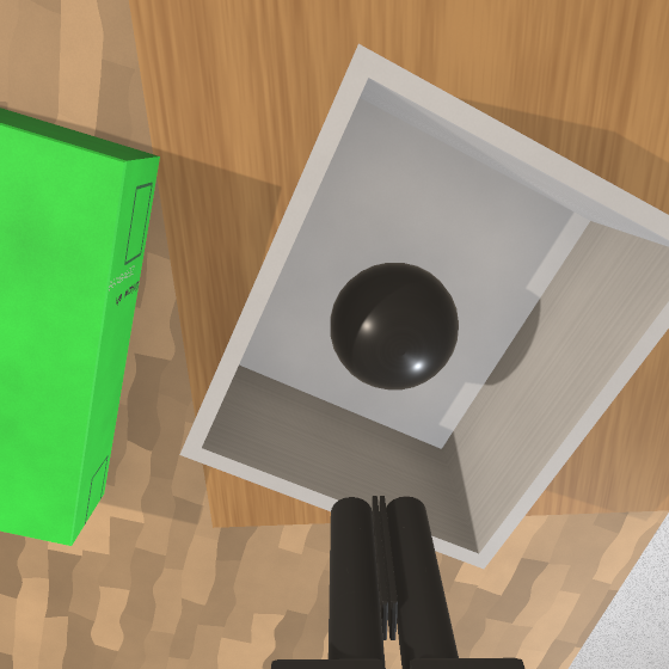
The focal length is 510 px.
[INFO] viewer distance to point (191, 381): 30.1 cm
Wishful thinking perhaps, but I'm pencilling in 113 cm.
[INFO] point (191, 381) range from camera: 30.1 cm
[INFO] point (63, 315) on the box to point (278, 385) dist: 11.7 cm
